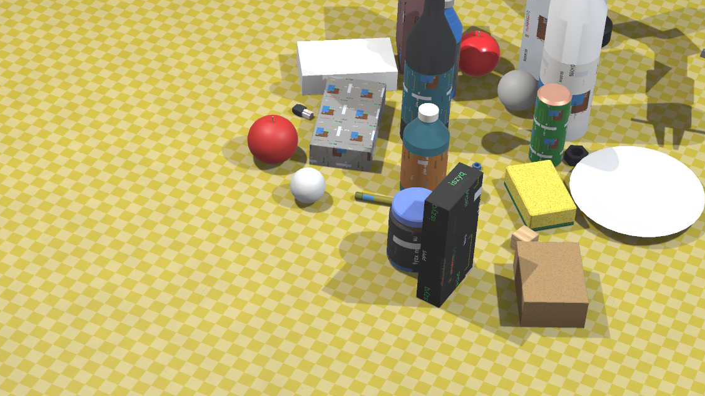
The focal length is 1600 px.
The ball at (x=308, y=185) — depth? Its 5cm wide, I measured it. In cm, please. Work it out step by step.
Physical size ≈ 5.0 cm, as given
Opposite edges: (290, 185), (325, 185)
Size in the image = 325 - 290 = 35 px
Depth = focal length * physical size / size in the image = 1600 * 5.0 / 35 = 228.6 cm
